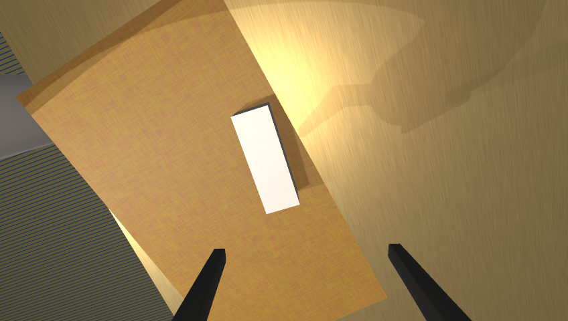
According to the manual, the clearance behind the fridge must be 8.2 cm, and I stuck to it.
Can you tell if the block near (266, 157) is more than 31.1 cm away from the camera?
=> no
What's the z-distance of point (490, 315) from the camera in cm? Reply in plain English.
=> It's 35.6 cm away.
